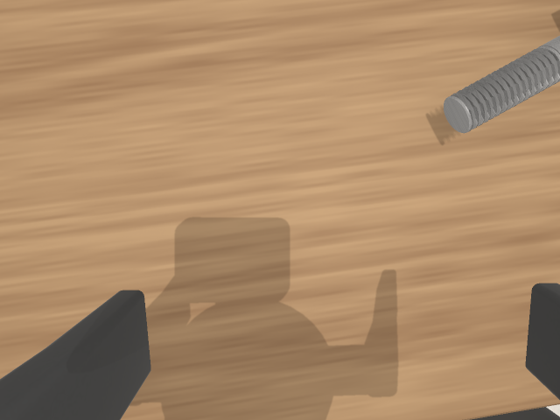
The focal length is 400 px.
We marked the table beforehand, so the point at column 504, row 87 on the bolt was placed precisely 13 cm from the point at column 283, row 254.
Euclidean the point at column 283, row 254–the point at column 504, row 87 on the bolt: 13 cm
